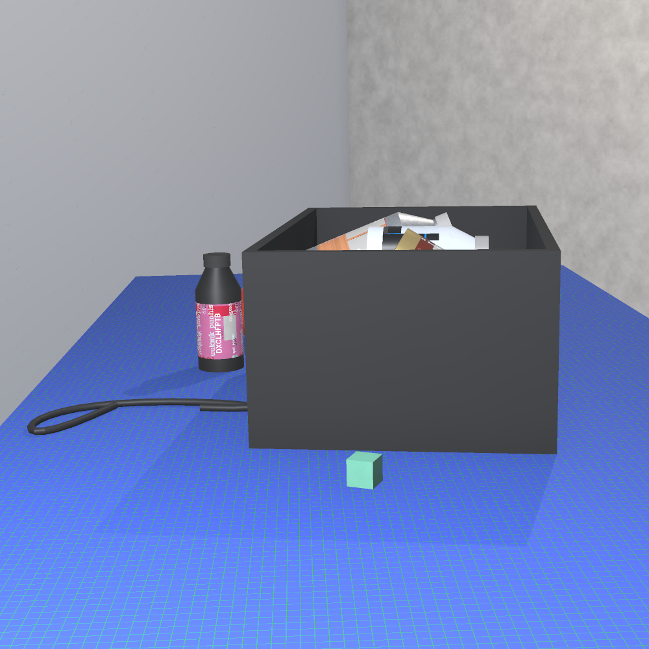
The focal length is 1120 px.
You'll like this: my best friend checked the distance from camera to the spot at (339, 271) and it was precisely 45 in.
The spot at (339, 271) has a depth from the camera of 45 in.
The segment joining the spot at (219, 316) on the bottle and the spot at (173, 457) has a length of 15 in.
